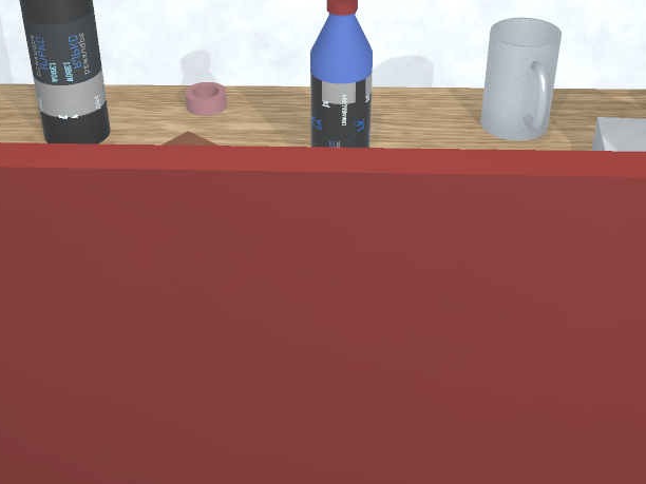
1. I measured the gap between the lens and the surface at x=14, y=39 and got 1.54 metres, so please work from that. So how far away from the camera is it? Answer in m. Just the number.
1.54
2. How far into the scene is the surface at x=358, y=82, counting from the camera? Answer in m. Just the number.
1.049
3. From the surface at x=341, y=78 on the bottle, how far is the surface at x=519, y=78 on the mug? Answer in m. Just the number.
0.213
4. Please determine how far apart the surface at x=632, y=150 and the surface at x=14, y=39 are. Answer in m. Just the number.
0.92
